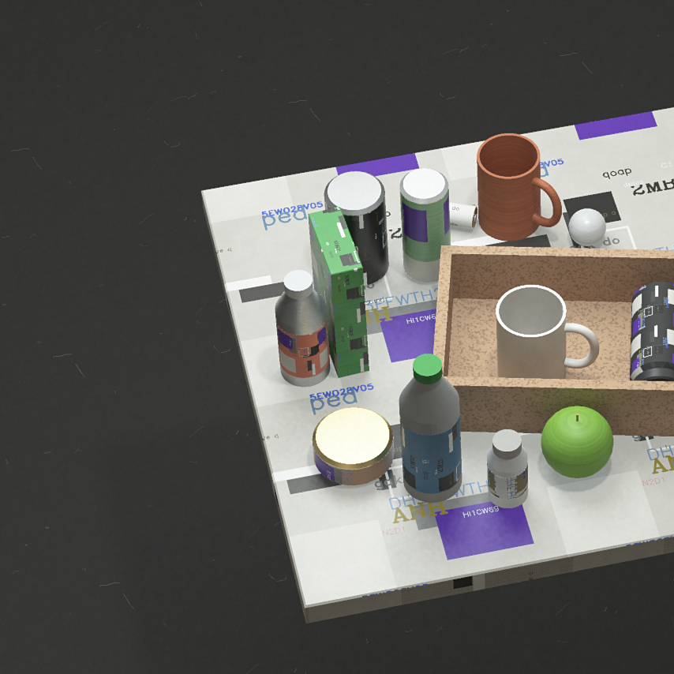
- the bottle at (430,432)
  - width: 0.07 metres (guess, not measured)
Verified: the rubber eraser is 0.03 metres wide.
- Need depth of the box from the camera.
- 3.83 metres
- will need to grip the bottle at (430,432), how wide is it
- 0.06 metres
